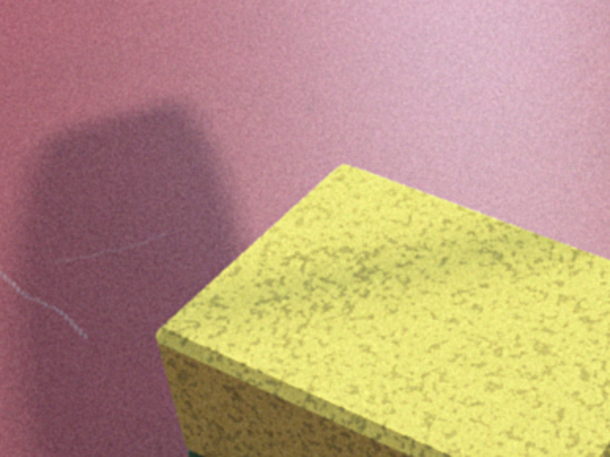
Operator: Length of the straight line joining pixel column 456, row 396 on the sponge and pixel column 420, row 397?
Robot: 0.6 cm.
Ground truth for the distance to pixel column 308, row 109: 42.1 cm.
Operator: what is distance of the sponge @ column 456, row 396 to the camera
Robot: 29.8 cm.
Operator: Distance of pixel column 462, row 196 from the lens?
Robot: 39 cm.
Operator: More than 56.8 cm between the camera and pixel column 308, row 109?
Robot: No.
